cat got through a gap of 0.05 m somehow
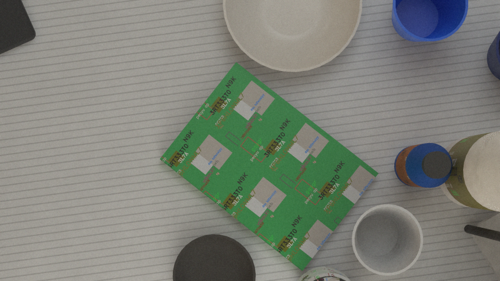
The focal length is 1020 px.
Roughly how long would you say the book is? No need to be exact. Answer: It measures roughly 0.22 m.
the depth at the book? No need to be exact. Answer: Maybe 1.24 m.
